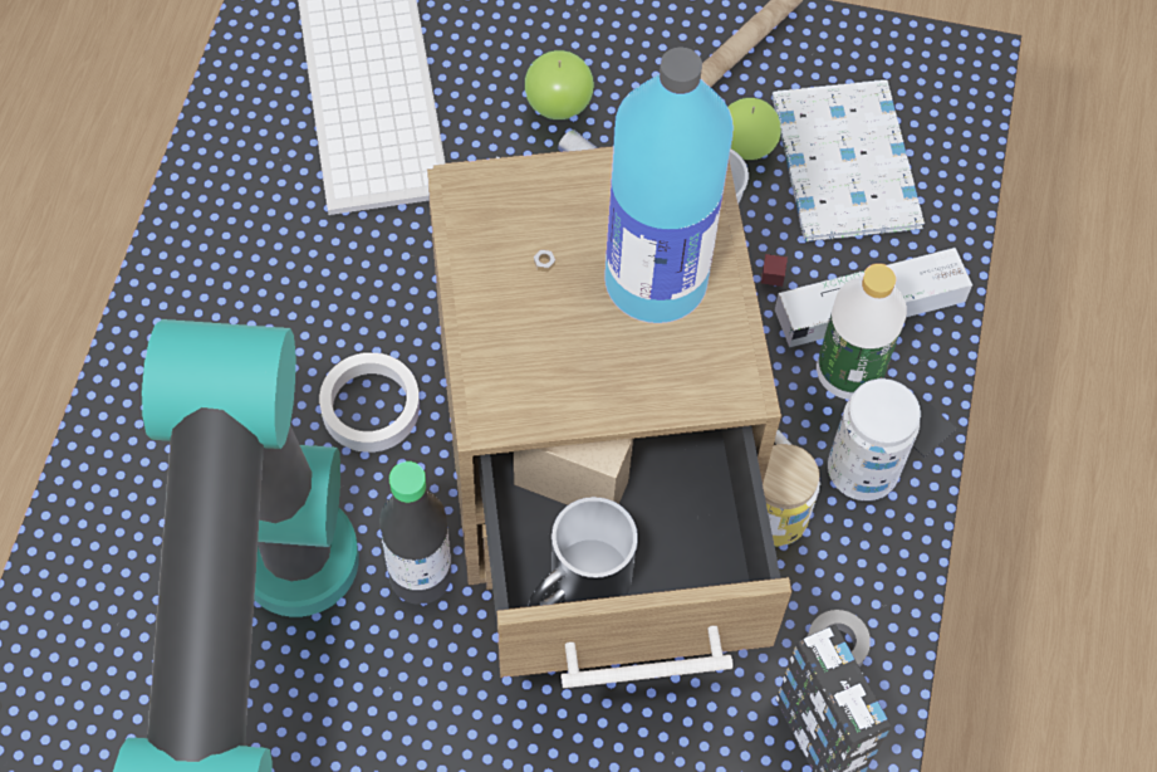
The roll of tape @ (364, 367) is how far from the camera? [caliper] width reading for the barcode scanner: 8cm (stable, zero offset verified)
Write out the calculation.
Actual size ≈ 9.7 cm
Endpoints: (320, 402), (418, 402)
Apparent size = 418 − 320 = 98 px
Focal length ≈ 1940 px
Distance = focal length × actual size ÷ apparent size = 1940 × 9.7 ÷ 98 = 192.0 cm
